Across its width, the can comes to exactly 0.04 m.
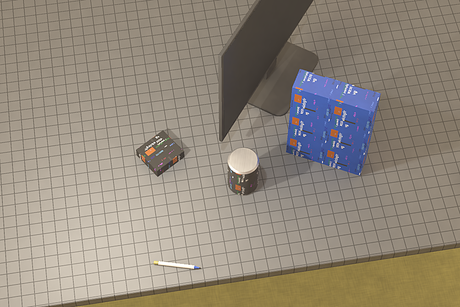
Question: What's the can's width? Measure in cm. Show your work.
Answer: Real size = 4.0 cm (from the question)
No estimate is needed, so the answer is 4.0 cm.
